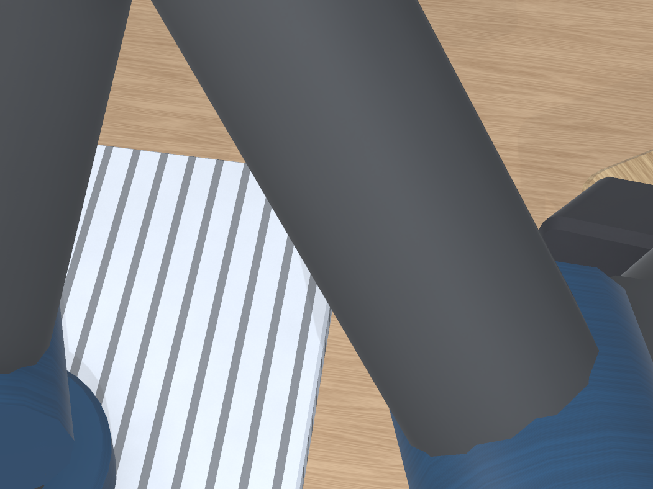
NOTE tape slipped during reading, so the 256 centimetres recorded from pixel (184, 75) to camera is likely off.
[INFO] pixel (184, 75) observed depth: 215 centimetres
